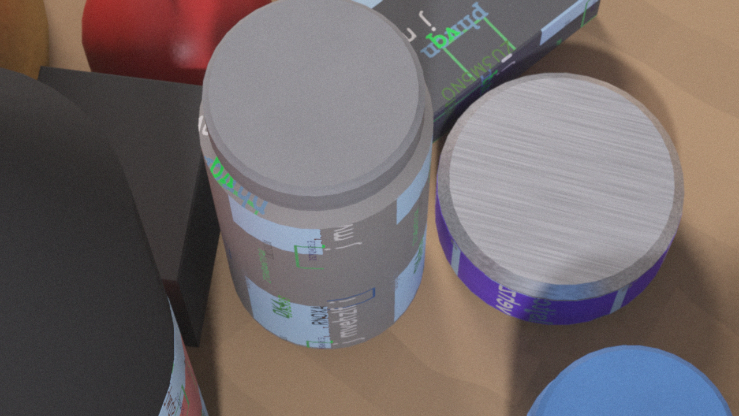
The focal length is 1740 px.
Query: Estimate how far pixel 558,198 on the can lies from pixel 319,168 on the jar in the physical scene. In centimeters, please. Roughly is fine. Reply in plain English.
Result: Looks like 13 cm.
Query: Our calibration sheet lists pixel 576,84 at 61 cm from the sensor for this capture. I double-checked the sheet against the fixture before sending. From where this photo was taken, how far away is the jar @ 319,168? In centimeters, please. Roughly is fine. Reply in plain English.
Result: 48 cm.
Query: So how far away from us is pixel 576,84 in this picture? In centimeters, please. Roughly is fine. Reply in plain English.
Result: The camera is 61 cm from pixel 576,84.
